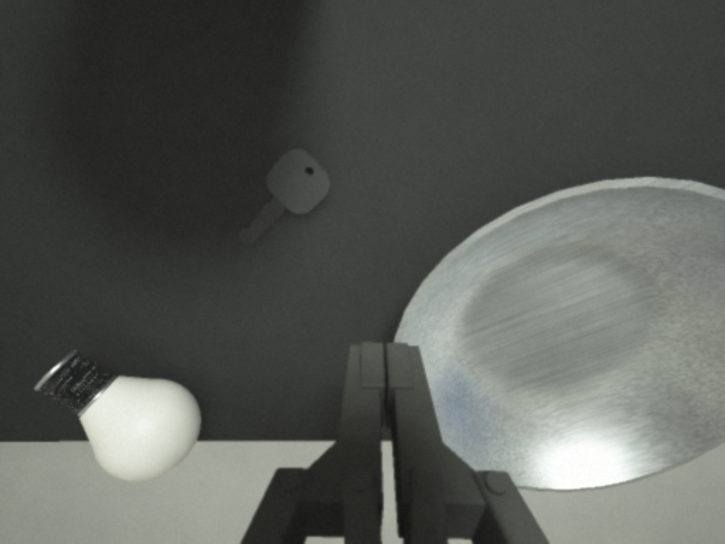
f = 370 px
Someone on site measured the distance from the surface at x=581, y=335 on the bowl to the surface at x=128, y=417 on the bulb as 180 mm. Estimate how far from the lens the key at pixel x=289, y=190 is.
~126 mm
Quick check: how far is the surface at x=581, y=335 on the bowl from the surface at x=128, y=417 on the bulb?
180 mm
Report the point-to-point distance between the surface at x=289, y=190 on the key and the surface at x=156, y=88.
~52 mm
